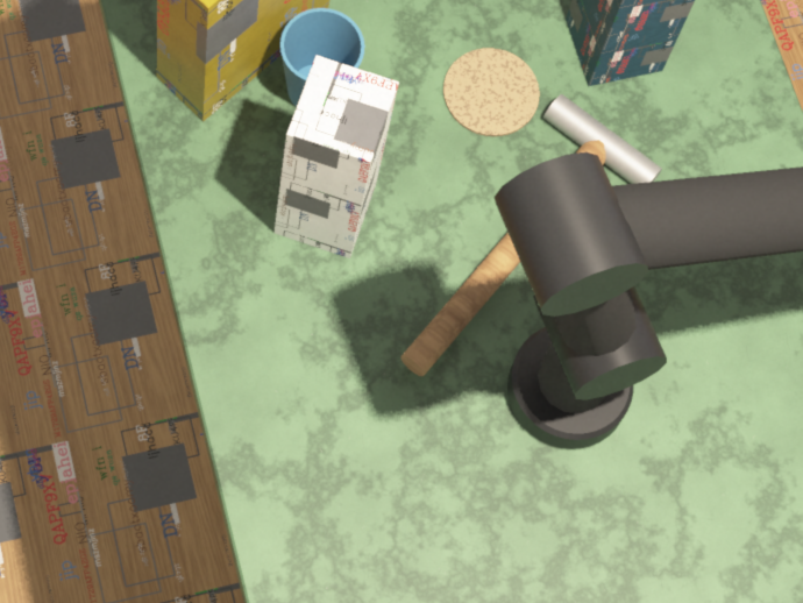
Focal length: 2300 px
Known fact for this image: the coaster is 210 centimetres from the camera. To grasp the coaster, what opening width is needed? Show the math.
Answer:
Depth ≈ 210.0 cm (your figure)
Opposite edges: (443, 91), (538, 91)
Size in the image = 538 − 443 = 95 px
Real size = depth × size in the image ÷ focal length = 210.0 × 95 ÷ 2300 = 8.7 cm
